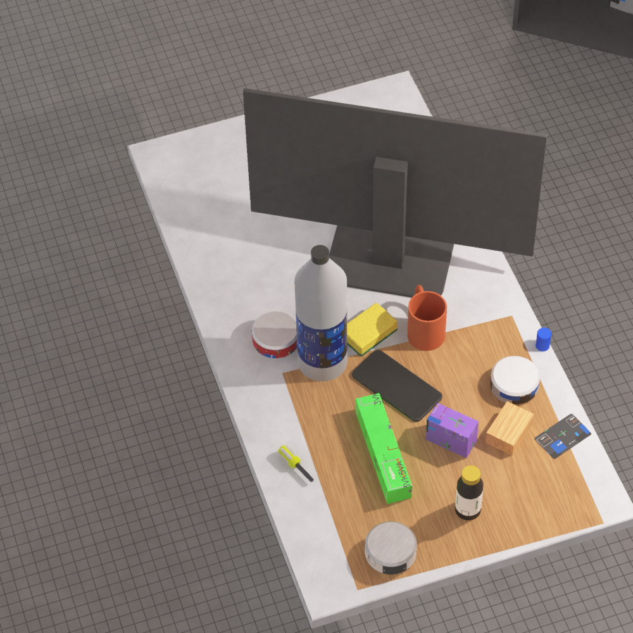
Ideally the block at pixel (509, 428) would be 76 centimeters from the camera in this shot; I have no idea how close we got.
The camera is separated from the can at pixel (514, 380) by 341 centimeters.
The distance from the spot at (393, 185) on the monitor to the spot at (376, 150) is 7 centimeters.
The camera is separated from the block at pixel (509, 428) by 336 centimeters.
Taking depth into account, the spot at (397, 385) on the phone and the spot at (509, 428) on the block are 22 centimeters apart.
